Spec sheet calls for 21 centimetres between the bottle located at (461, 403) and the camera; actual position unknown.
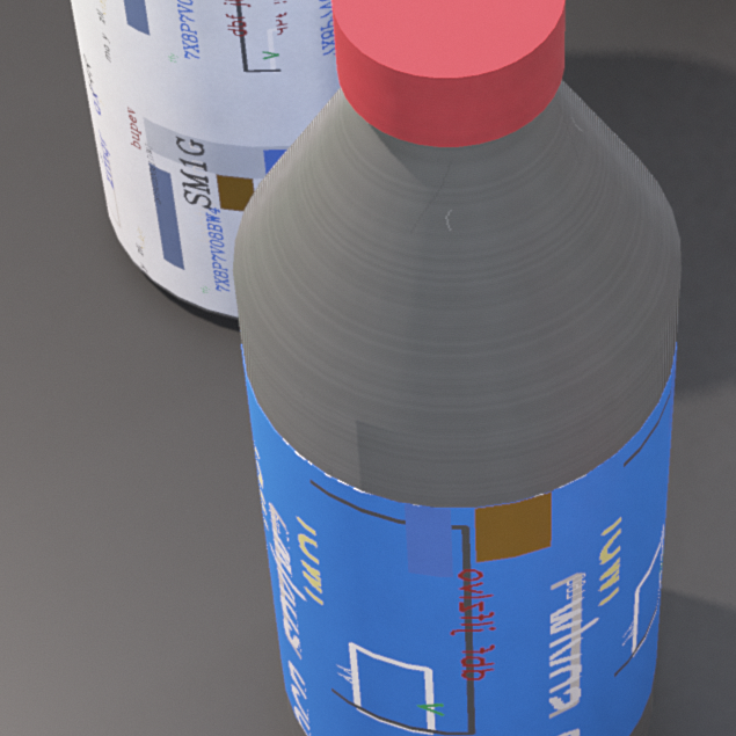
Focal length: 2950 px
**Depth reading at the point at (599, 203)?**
Approximately 40 centimetres.

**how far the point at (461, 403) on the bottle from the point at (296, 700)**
Approximately 10.8 centimetres.

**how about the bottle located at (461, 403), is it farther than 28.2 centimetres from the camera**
Yes.

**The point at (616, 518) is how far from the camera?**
Approximately 43.4 centimetres.

